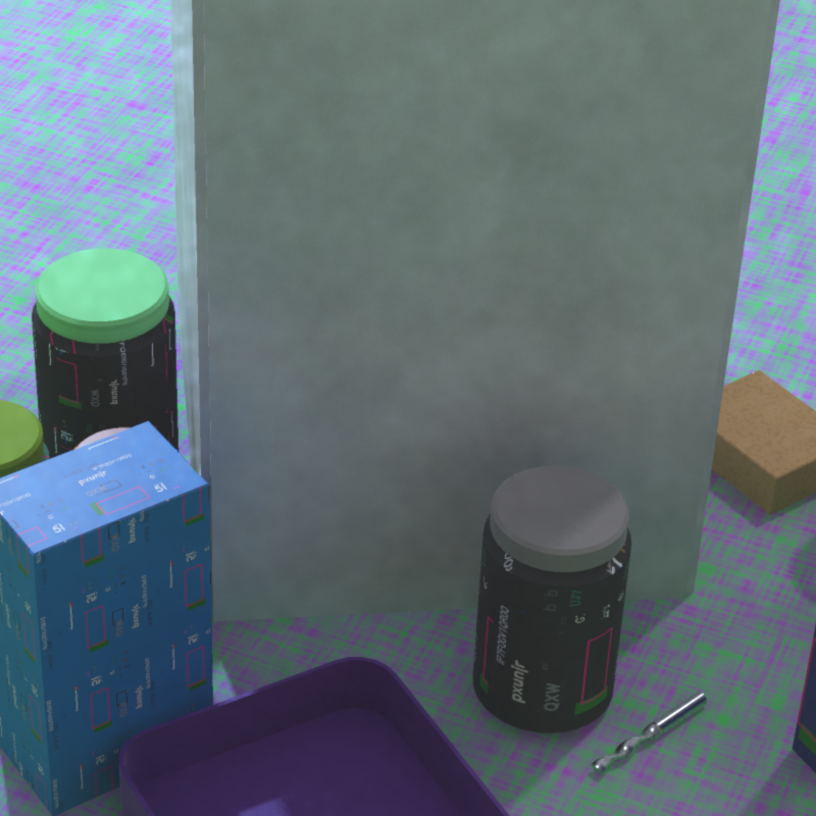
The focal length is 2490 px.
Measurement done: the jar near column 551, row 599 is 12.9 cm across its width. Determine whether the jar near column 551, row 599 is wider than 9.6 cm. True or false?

true

